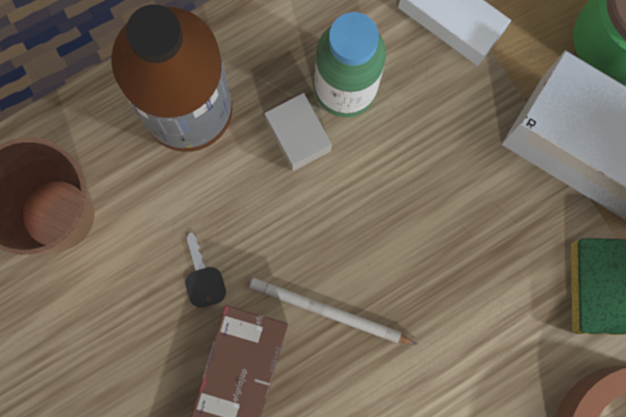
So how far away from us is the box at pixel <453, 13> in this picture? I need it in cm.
76.5

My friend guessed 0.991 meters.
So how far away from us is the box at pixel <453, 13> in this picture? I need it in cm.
76.5

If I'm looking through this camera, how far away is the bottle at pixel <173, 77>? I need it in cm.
62.9

